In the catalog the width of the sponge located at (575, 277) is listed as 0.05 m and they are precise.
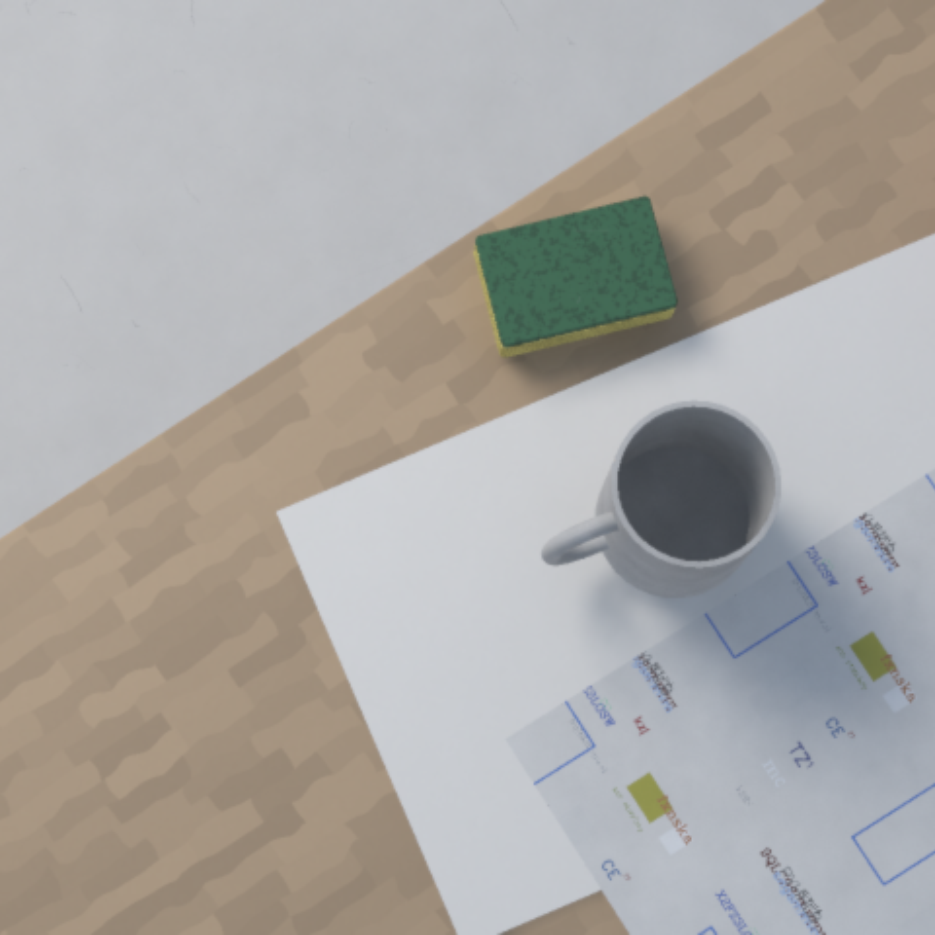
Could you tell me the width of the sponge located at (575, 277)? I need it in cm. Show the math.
Actual span = 5.0 cm (as stated)
Answer: 5.0 cm
